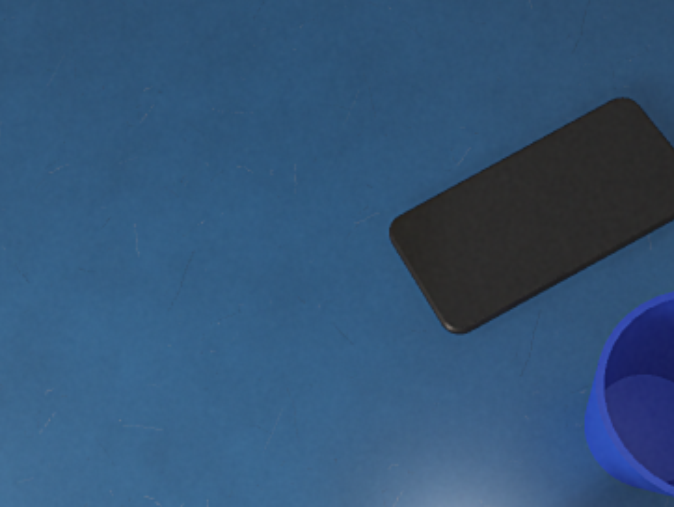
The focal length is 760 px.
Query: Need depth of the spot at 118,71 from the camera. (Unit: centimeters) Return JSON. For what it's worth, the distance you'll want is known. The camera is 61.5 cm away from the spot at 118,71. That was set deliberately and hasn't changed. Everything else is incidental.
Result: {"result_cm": 61.5}
